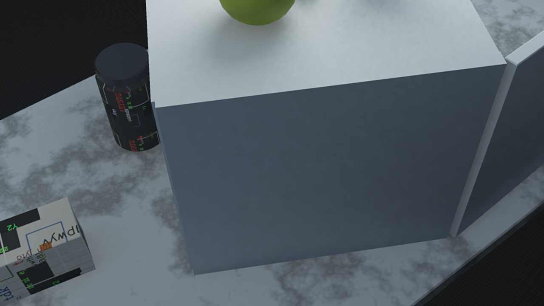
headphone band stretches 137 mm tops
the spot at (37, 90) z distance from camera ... 2332 mm
